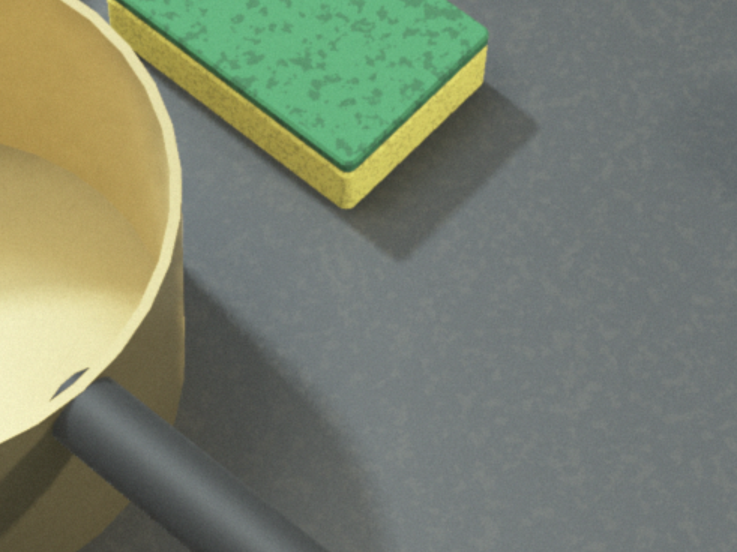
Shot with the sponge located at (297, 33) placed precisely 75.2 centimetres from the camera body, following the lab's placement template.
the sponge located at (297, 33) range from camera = 75.2 centimetres.
